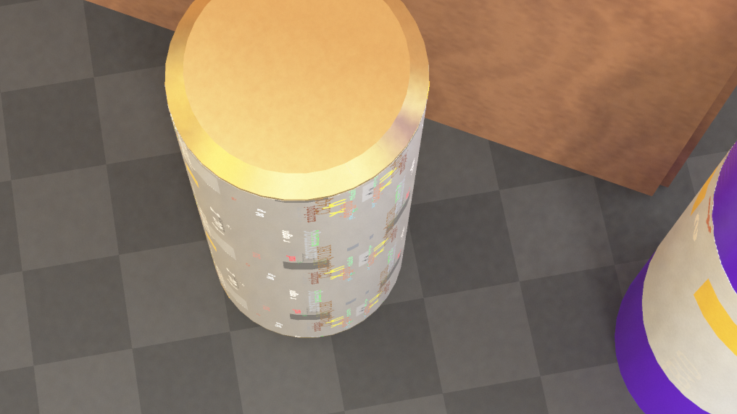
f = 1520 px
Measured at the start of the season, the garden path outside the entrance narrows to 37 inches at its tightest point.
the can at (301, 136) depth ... 11.7 inches
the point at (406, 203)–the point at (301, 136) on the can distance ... 2.3 inches
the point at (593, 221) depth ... 17.1 inches
